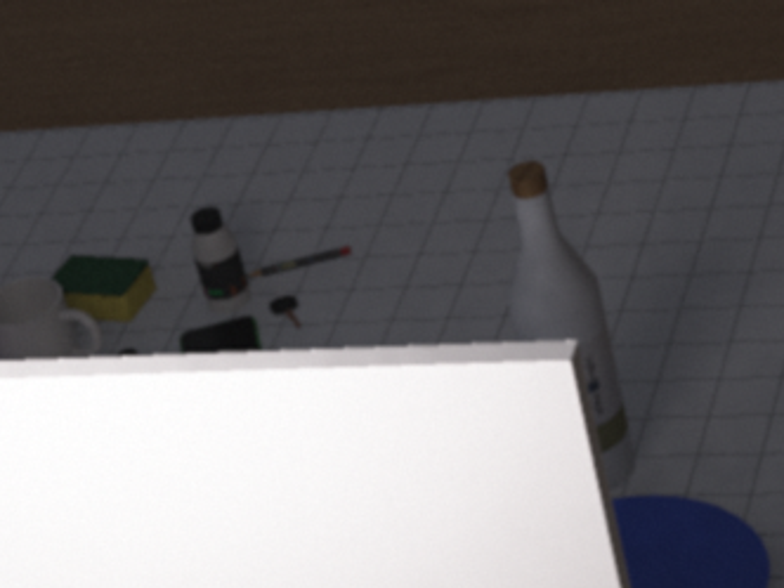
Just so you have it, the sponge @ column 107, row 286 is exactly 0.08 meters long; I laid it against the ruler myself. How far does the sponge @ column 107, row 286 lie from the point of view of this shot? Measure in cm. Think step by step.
Real size = 8.0 cm (as stated)
Opposite edges: (62, 286), (154, 291)
Size in the image = √((154 − 62)² + (291 − 286)²) = 92 px
Focal length ≈ 3230 px
Depth = focal length × real size ÷ size in the image = 3230 × 8.0 ÷ 92 = 280.9 cm
